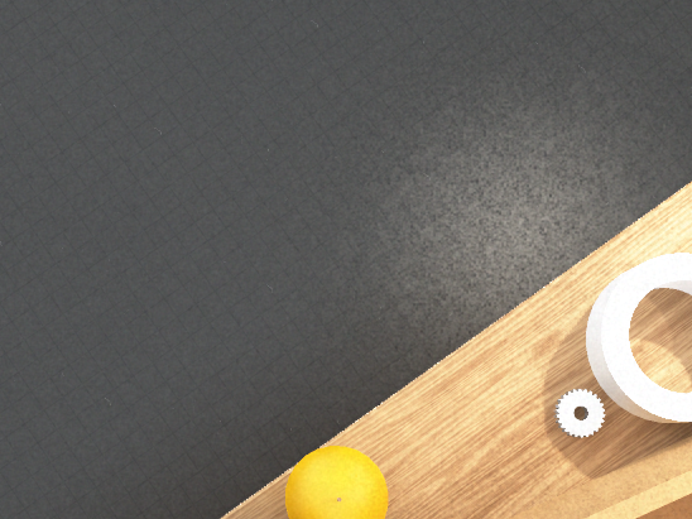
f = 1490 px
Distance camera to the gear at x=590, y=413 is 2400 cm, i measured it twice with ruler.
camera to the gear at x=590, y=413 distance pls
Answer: I think there's been a mix-up: it looks like 103.8 cm, not 2400 cm.
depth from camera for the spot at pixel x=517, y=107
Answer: 178.4 cm.
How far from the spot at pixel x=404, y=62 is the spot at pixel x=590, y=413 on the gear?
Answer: 82.6 cm.
